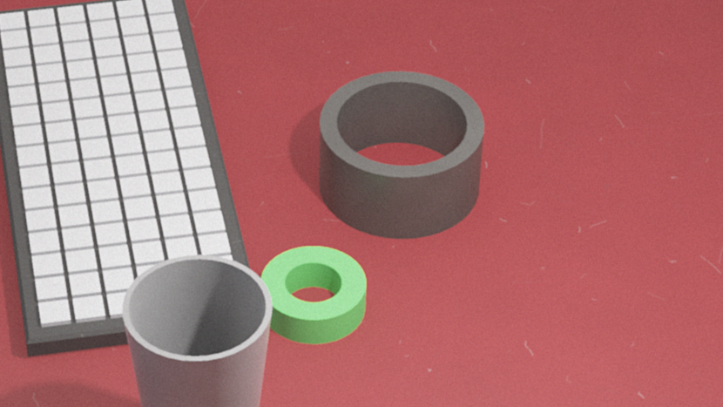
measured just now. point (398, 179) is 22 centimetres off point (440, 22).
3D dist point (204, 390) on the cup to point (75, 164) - 28.3 centimetres.
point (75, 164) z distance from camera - 137.1 centimetres.
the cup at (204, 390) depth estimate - 113.1 centimetres.
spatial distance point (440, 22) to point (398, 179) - 22 centimetres.
